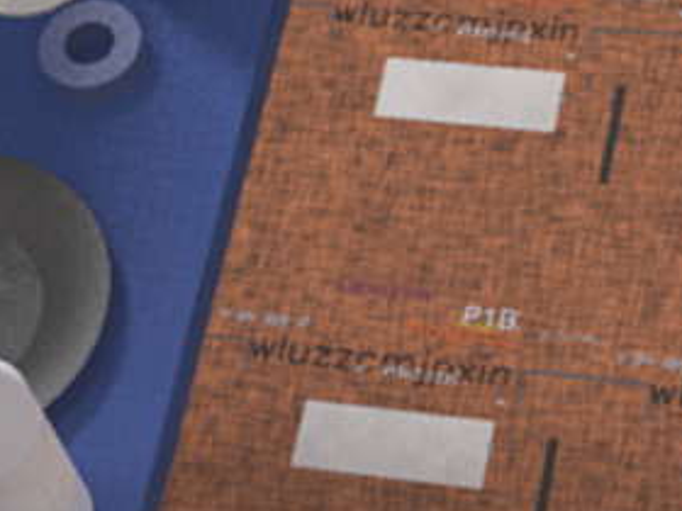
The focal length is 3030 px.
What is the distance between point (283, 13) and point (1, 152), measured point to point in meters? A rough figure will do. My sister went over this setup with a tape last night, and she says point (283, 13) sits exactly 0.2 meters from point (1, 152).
0.2

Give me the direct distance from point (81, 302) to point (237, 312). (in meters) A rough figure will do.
1

